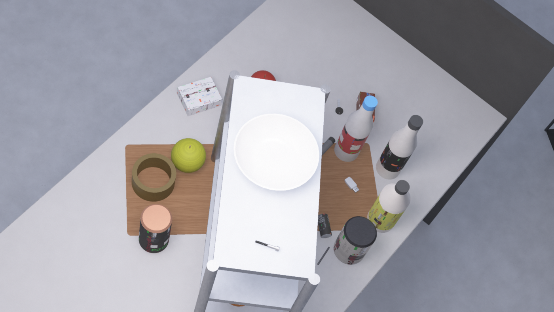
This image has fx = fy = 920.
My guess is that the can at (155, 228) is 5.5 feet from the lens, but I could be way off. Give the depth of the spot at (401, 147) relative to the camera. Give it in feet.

roughly 6.8 feet

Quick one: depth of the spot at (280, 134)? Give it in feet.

roughly 5.8 feet

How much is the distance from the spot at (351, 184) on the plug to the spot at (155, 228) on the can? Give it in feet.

roughly 1.6 feet

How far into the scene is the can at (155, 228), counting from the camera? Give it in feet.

roughly 6.2 feet

